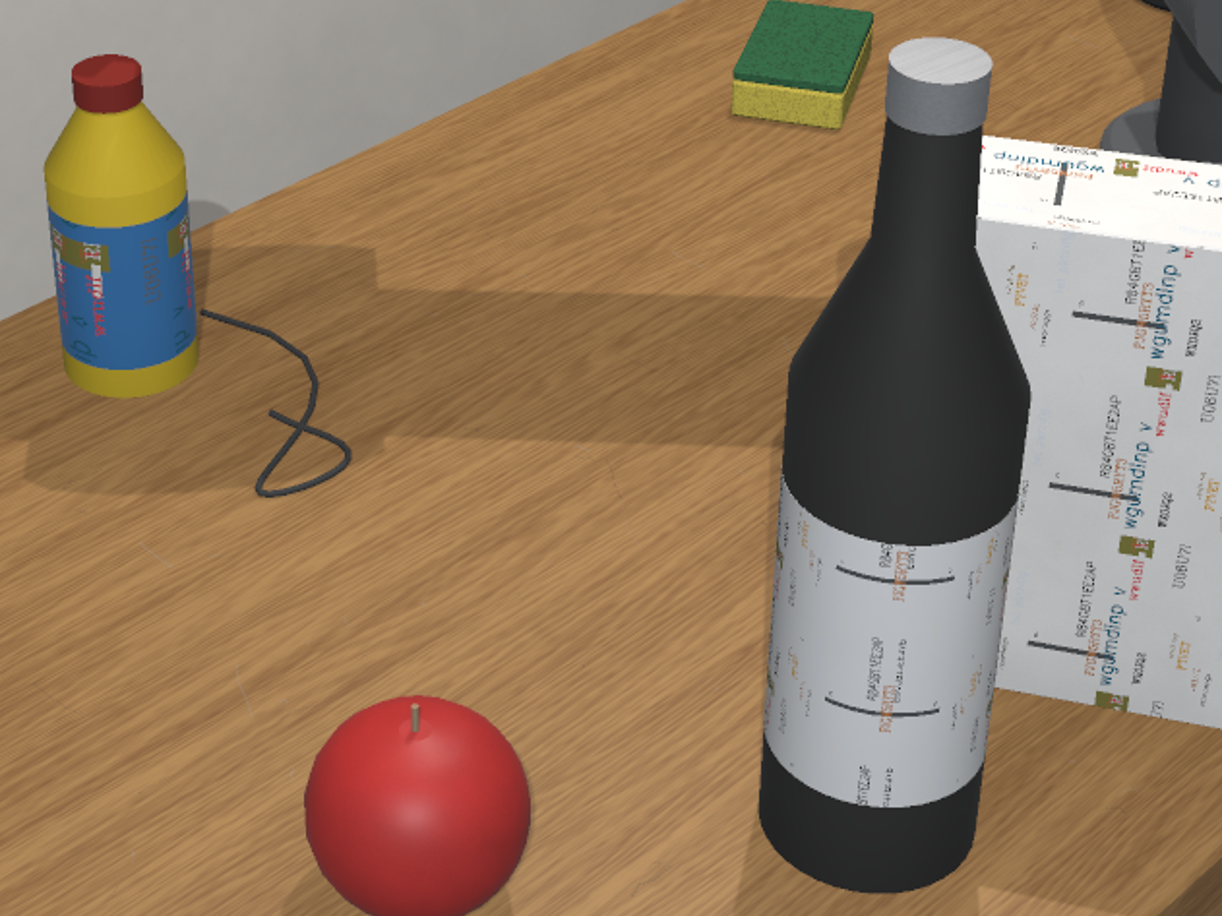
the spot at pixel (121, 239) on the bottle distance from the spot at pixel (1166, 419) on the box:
0.445 m
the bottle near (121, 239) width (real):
0.06 m
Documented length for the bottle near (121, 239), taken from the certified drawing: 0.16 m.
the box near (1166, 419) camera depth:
0.92 m
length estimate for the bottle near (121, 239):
0.16 m
